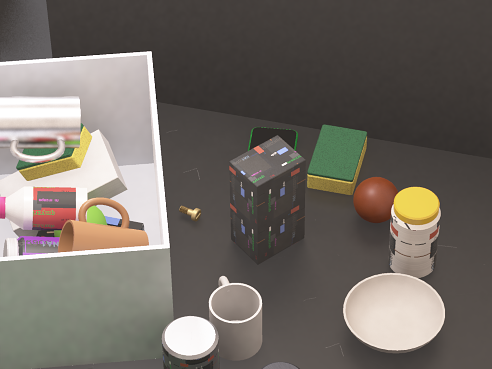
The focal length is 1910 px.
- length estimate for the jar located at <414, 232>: 0.4 feet
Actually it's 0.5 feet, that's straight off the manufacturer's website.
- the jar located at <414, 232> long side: 0.5 feet
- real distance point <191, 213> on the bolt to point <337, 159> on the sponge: 0.9 feet
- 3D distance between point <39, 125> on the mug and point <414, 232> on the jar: 2.1 feet
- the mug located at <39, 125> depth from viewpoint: 10.1 feet
